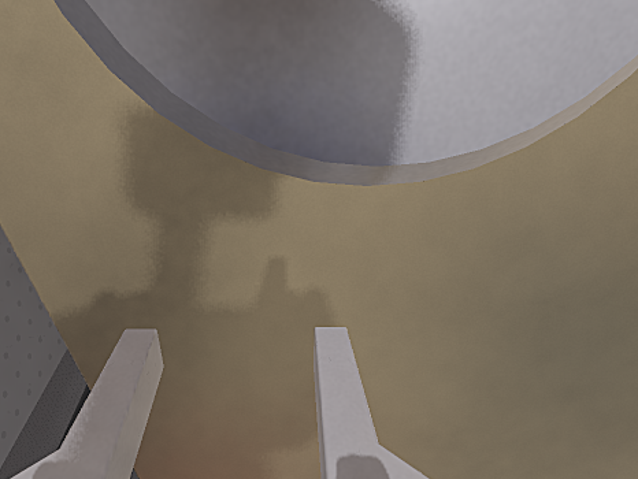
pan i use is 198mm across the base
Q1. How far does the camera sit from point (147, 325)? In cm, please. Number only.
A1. 19.5

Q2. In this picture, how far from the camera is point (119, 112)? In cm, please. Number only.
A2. 15.1

